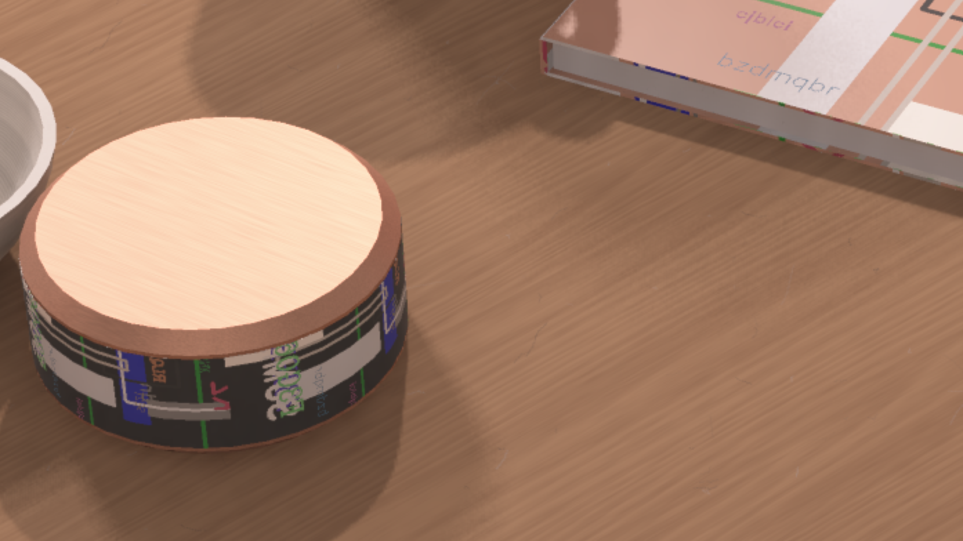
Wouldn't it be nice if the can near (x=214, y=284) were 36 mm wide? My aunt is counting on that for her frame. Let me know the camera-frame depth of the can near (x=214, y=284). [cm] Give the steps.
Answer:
True span: about 8.3 cm
Edge pixels: (25, 299), (404, 271)
Span in pixels = sqrt((404 - 25)^2 + (299 - 271)^2) = 380 px
Focal length: about 4900 px
Depth = focal length * true span / span in pixels = 4900 * 8.3 / 380 = 107.0 cm
